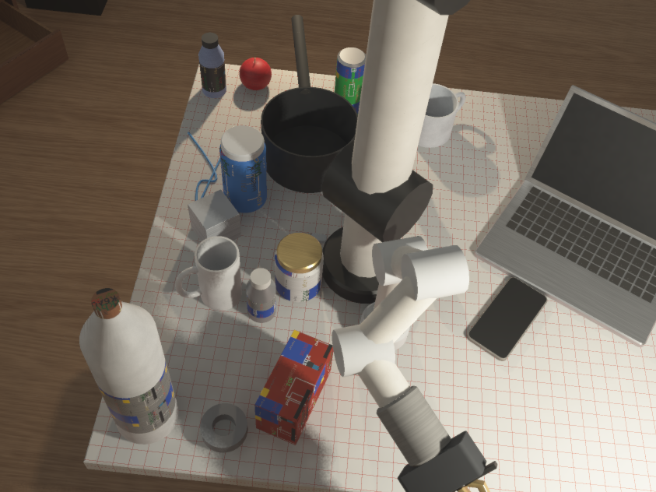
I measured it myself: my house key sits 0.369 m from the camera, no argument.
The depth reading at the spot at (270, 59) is 2.488 m.
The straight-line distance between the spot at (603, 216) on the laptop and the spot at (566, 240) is 0.09 m.
